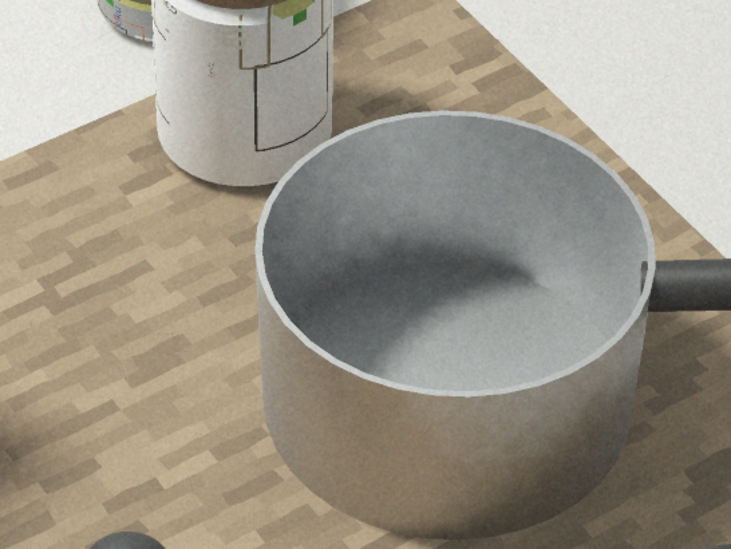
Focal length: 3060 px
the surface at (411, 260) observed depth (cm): 142
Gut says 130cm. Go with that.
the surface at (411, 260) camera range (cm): 142
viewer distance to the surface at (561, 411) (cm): 127
